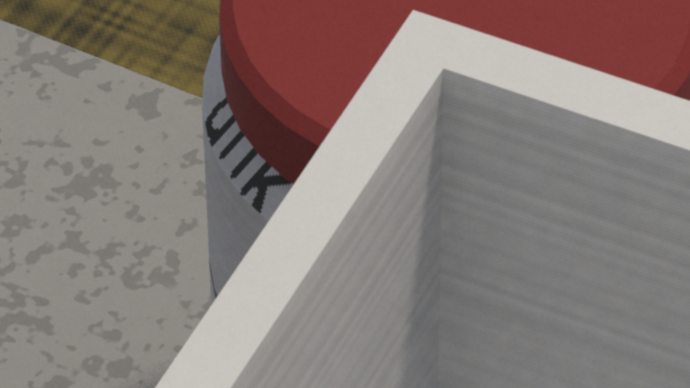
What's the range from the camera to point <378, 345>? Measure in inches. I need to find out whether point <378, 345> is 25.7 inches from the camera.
19.2 inches
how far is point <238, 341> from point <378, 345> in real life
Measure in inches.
1.8 inches
